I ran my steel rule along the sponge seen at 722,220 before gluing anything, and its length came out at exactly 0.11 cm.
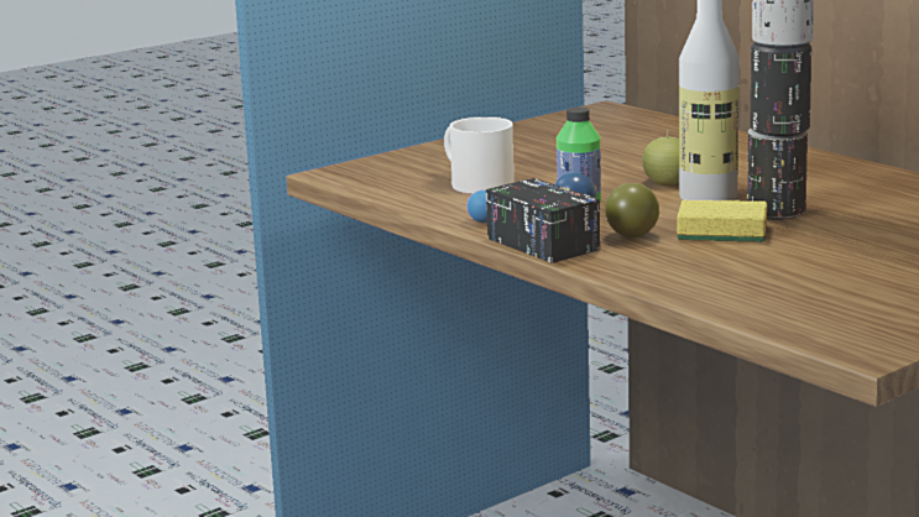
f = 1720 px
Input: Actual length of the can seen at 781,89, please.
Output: approximately 0.11 m
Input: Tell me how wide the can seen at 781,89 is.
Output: approximately 0.07 m
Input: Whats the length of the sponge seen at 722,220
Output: That 0.11 cm doesn't fit this picture. I'd estimate 0.11 m.
